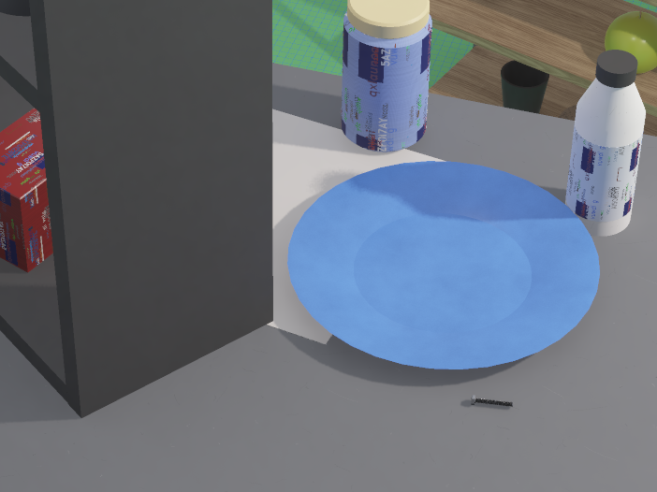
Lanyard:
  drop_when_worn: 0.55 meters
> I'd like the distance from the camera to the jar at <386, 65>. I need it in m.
1.66 meters
